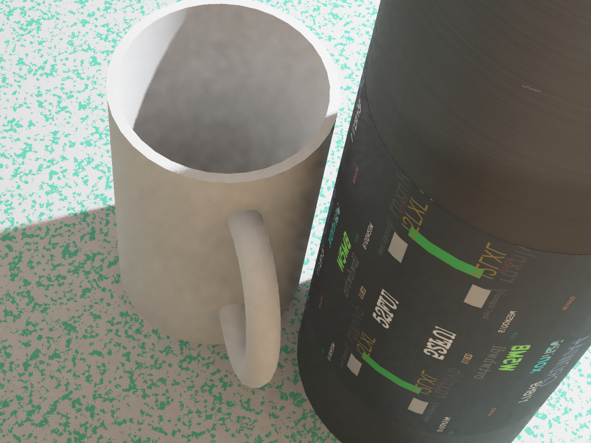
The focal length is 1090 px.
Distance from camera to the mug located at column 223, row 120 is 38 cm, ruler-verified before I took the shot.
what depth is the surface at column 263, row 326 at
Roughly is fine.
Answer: 31 cm
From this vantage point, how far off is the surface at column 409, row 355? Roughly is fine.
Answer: 30 cm
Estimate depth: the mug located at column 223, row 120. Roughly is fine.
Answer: 38 cm
